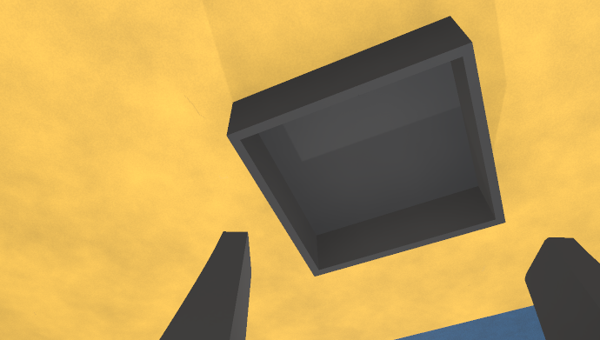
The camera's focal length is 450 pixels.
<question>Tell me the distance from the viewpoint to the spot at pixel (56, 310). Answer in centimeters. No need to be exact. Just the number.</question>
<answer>36</answer>
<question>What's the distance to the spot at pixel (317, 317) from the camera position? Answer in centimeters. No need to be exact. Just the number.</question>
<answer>37</answer>
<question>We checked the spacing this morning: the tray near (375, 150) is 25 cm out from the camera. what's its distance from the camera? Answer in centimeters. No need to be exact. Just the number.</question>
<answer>25</answer>
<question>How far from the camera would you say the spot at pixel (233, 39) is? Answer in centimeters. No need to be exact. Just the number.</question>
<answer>21</answer>
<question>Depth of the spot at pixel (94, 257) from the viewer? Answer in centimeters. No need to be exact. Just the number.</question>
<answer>30</answer>
